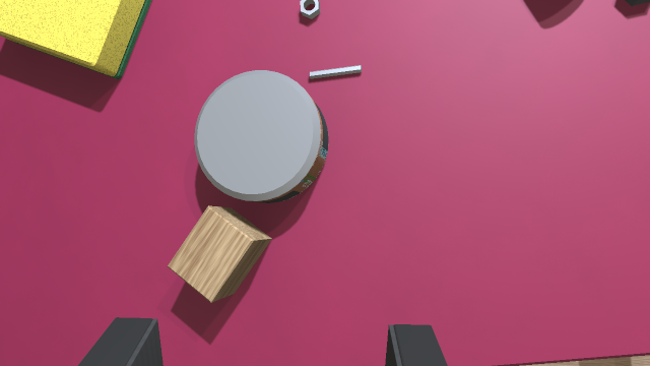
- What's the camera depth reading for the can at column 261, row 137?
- 11 inches
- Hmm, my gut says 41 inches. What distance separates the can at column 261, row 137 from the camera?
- 11 inches
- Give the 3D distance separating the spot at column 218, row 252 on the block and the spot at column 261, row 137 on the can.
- 3 inches
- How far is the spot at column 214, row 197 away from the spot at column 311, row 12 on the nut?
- 5.8 inches
